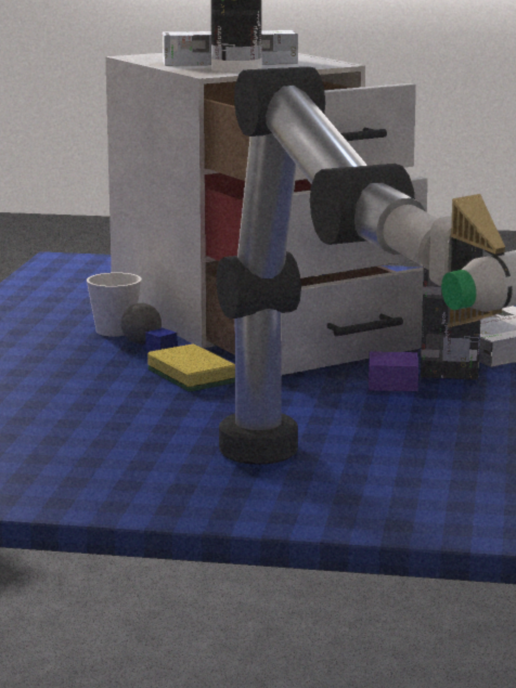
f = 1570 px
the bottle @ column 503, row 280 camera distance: 1.22 m
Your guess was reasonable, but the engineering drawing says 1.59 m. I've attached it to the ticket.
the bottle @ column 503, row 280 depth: 1.59 m
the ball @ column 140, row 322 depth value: 2.8 m
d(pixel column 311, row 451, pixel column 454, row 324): 0.68 m
